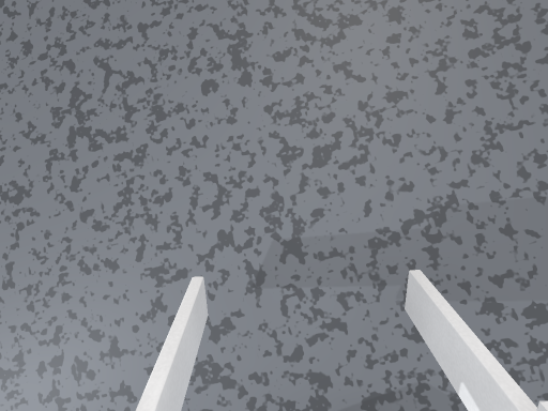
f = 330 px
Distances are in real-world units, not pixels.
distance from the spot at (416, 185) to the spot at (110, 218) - 125 millimeters
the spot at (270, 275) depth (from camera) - 127 millimeters
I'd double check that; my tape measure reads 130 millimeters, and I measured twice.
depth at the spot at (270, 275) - 130 millimeters
